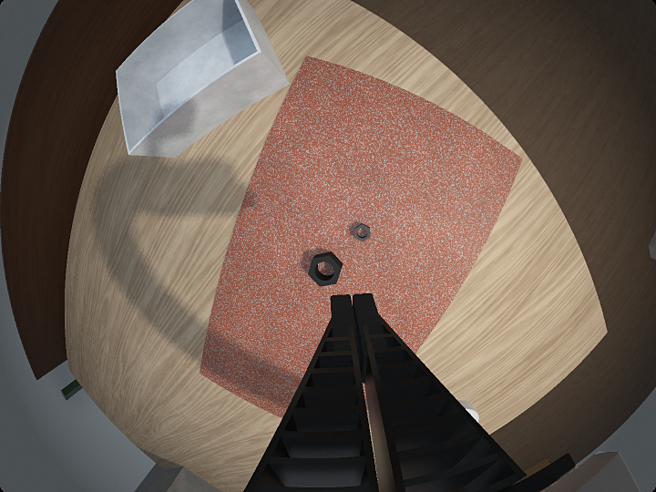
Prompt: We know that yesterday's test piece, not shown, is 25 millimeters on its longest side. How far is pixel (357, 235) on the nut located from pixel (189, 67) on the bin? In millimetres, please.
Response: 321 millimeters

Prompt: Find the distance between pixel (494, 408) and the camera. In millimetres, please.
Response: 294 millimeters

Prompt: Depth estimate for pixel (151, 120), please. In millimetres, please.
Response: 248 millimeters

